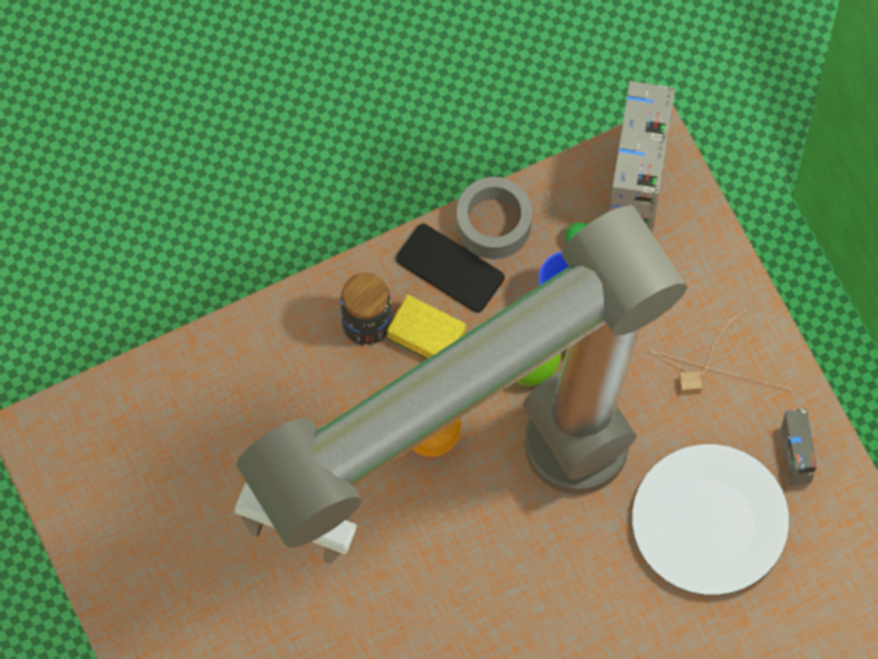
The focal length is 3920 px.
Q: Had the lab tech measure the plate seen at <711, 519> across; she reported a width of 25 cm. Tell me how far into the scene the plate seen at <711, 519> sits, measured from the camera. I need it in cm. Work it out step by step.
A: Real span = 25.0 cm, as given
Edge pixels: (656, 464), (765, 573)
Apparent span = sqrt((765 - 656)^2 + (573 - 464)^2) = 154 px
Distance = focal length * real span / apparent span = 3920 * 25.0 / 154 = 636.4 cm
